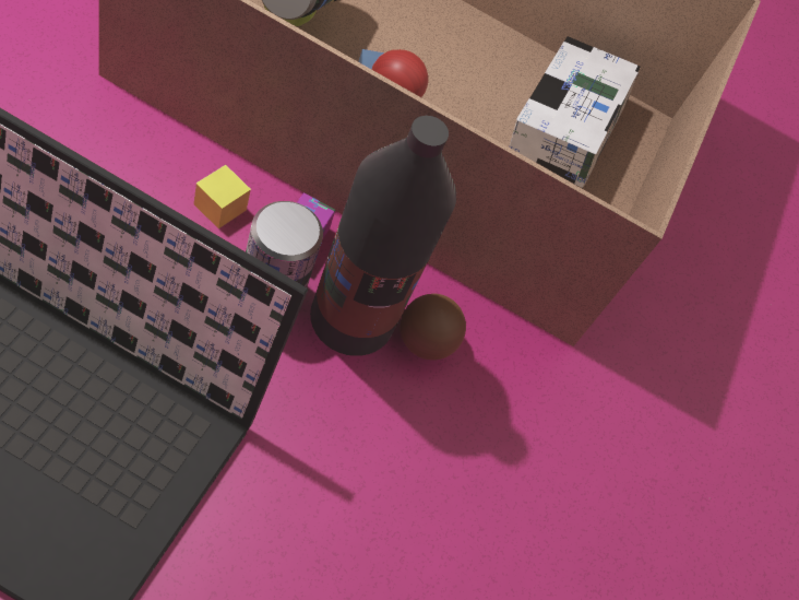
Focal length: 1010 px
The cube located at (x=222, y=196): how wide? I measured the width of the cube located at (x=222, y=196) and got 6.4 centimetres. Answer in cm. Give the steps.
Real size ≈ 6.4 cm, as given
So the width is 6.4 cm.
